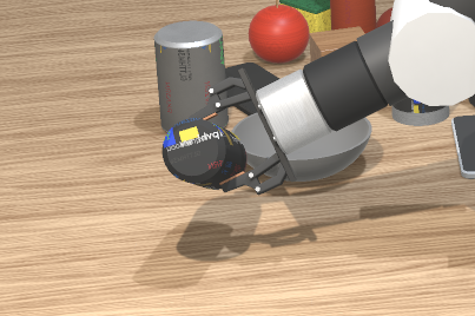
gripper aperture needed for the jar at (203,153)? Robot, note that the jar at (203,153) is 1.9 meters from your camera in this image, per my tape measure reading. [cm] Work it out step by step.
Depth = 190.0 cm (given)
Opposite edges: (194, 184), (214, 124)
Size in the image = √((214 − 194)² + (184 − 124)²) = 63 px
Focal length ≈ 2590 px
True size = depth × size in the image ÷ focal length = 190.0 × 63 ÷ 2590 = 4.6 cm
